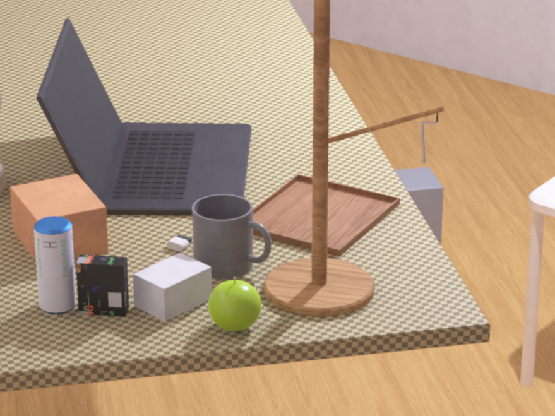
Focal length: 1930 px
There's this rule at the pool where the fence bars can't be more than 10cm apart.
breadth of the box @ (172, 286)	8cm
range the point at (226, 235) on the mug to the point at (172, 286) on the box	14cm
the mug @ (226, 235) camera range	280cm
